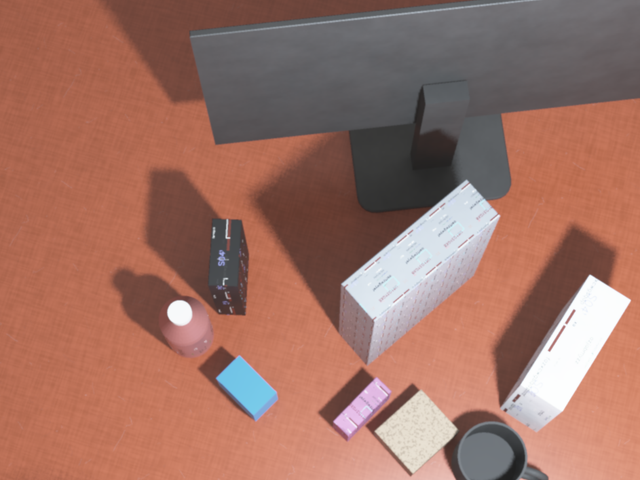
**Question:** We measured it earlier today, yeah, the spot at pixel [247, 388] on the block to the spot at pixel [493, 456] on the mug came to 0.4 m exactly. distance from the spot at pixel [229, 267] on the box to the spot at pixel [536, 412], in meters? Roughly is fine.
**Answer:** 0.5 m

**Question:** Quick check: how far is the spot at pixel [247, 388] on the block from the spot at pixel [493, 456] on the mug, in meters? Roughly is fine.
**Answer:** 0.4 m

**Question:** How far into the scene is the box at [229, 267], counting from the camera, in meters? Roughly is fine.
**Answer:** 2.1 m

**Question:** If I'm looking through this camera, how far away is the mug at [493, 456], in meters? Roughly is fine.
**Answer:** 2.2 m

